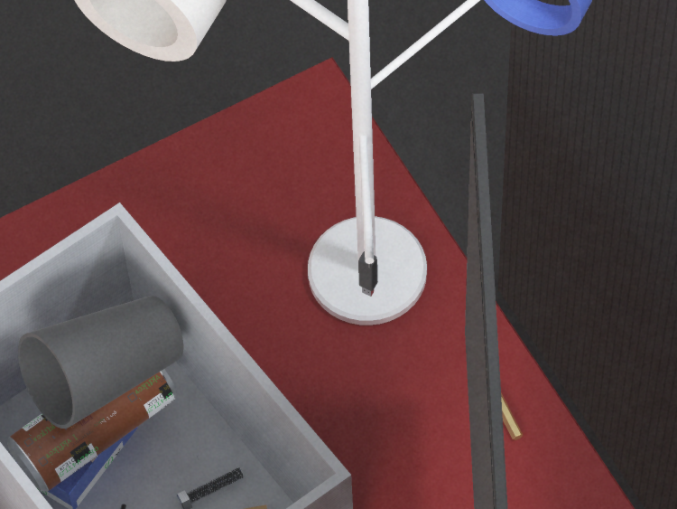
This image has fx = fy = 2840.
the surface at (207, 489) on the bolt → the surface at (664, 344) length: 0.57 m
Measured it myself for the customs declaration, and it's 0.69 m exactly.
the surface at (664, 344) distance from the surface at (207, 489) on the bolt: 0.69 m
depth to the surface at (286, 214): 2.97 m
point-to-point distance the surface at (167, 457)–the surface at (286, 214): 0.3 m
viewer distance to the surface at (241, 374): 2.68 m
